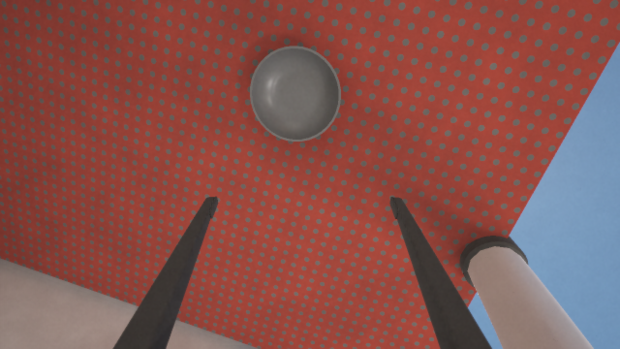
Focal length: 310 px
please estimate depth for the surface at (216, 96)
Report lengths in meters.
0.471 m
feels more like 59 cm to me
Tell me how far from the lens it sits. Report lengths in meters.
0.471 m
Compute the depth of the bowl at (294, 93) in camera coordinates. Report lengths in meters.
0.447 m
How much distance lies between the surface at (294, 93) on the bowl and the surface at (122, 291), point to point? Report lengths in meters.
0.532 m
